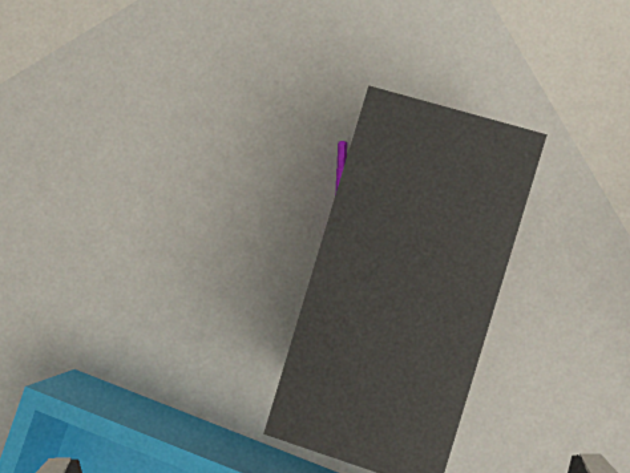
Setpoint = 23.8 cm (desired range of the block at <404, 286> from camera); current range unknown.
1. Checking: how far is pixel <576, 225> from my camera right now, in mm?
The distance between the lens and pixel <576, 225> is 243 millimetres.
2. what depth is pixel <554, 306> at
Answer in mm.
The depth of pixel <554, 306> is 243 millimetres.
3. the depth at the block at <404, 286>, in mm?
Seen from the camera, the block at <404, 286> lies at a depth of 180 millimetres.
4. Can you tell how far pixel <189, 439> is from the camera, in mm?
Pixel <189, 439> has a depth from the camera of 238 millimetres.
